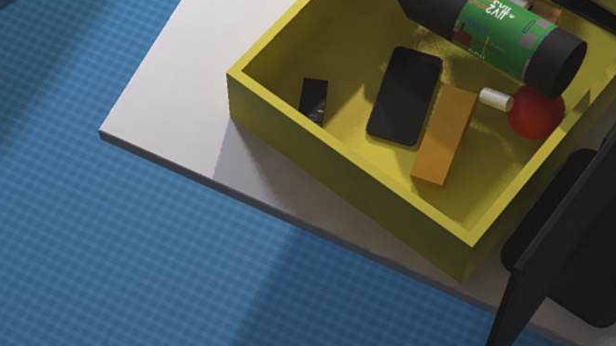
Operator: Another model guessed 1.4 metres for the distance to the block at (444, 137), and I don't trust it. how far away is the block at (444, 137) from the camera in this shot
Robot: Roughly 1.79 metres
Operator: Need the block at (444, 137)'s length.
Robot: Roughly 0.14 metres
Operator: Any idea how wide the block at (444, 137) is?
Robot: Roughly 0.05 metres
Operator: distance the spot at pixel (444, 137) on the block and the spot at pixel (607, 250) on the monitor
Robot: Roughly 0.26 metres
